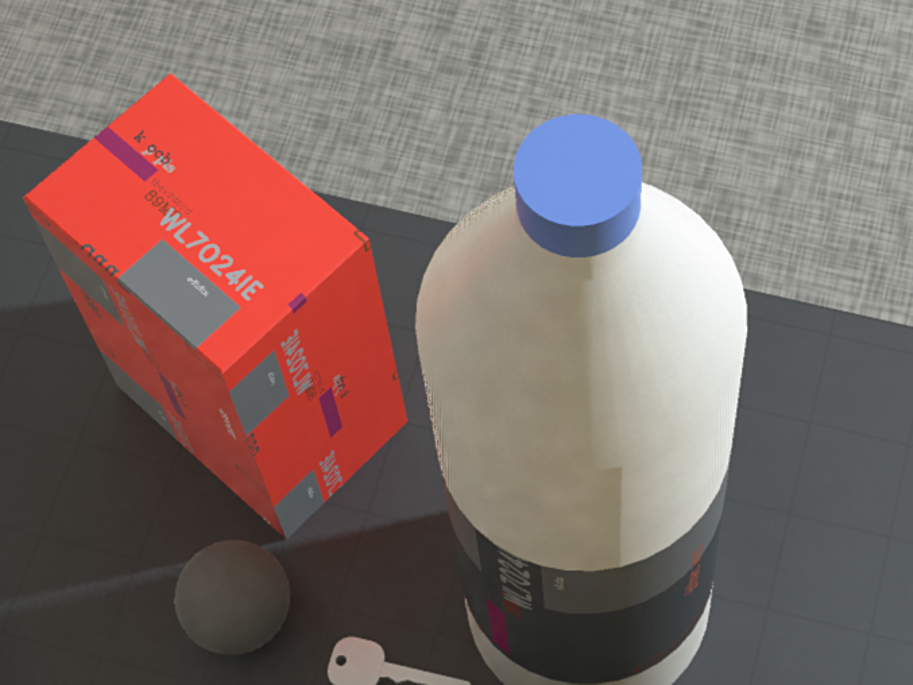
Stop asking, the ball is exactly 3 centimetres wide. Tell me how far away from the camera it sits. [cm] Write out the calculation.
True span ~ 3.0 cm (your figure)
Endpoints: (175, 598), (289, 598)
Span in pixels = 289 - 175 = 114 px
Focal length ~ 2130 px
Depth = focal length * true span / span in pixels = 2130 * 3.0 / 114 = 56.1 cm
